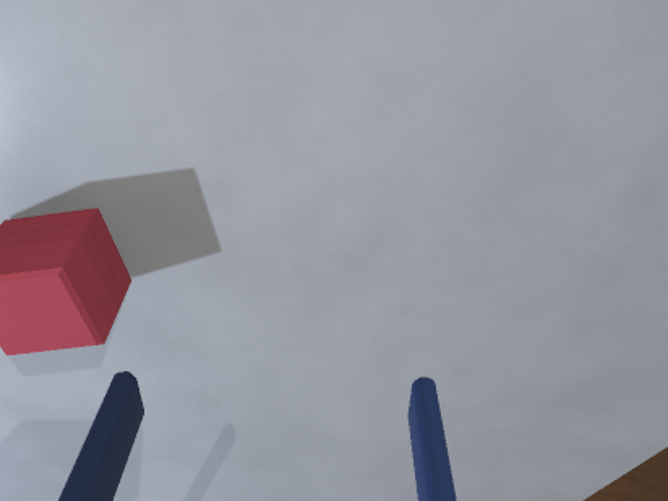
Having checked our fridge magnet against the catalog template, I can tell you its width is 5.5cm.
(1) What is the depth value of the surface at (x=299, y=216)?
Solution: around 19.7cm
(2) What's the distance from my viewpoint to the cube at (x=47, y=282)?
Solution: around 16.9cm
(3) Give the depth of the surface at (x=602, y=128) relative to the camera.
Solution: around 17.6cm
